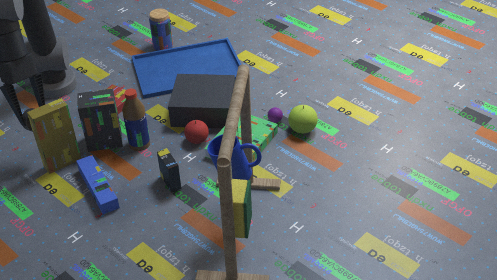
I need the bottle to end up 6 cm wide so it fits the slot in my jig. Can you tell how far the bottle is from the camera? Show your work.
True size ≈ 5.7 cm
Edge pixels: (124, 121), (146, 117)
Size in pixels = sqrt((146 - 124)^2 + (121 - 117)^2) = 22 px
Focal length ≈ 680 px
Depth = focal length * true size / size in pixels = 680 * 5.7 / 22 = 176.2 cm
